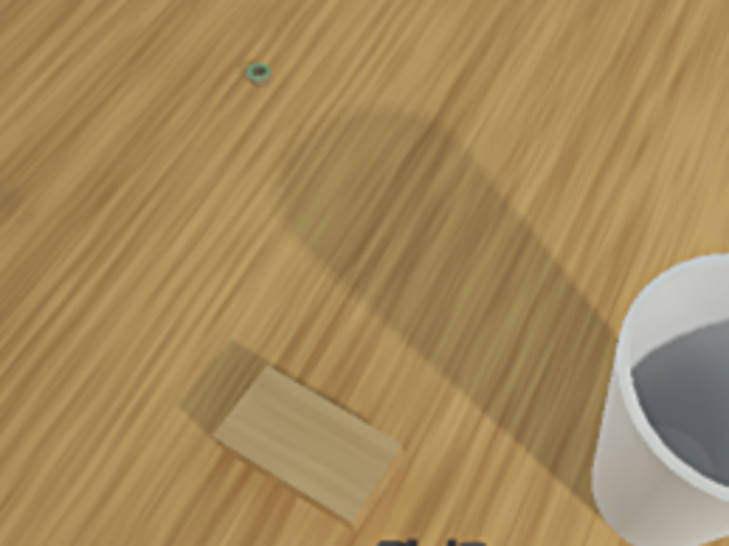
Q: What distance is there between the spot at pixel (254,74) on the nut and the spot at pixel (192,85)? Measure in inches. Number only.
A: 1.1
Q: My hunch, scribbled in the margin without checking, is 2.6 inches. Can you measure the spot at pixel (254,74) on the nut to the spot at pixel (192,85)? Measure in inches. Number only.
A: 1.1
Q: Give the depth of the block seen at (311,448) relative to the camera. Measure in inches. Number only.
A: 10.9
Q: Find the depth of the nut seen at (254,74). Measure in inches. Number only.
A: 15
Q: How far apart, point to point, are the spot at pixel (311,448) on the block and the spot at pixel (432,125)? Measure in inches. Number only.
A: 6.2
